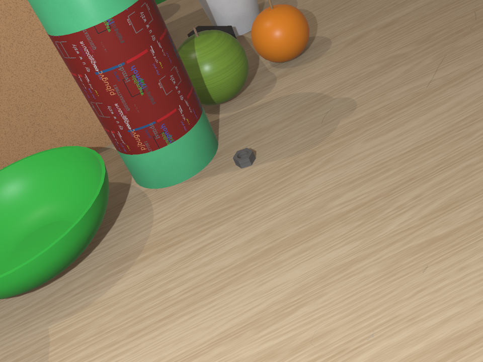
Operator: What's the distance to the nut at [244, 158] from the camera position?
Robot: Around 0.47 m
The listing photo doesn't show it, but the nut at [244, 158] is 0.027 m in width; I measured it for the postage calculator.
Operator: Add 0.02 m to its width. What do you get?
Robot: 0.047 m
